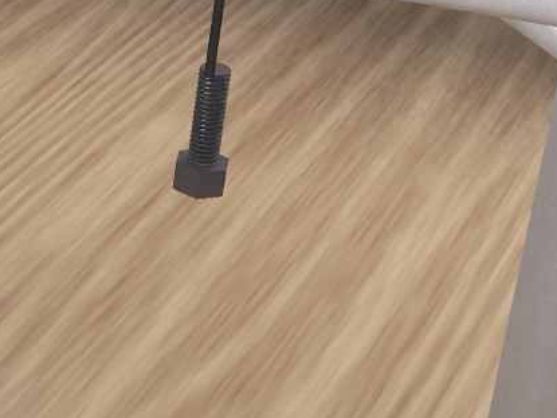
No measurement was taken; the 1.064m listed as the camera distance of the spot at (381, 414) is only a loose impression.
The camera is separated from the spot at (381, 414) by 0.813m.
